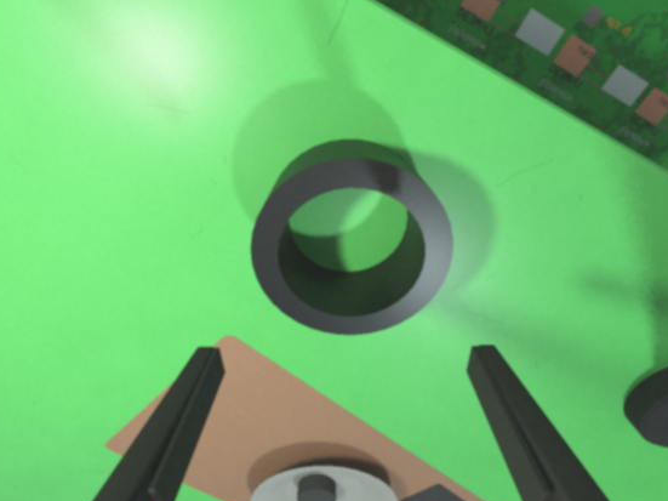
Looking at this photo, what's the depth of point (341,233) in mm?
215 millimeters.
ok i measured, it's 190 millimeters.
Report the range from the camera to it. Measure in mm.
190 millimeters.
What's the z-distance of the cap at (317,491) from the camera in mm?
294 millimeters.
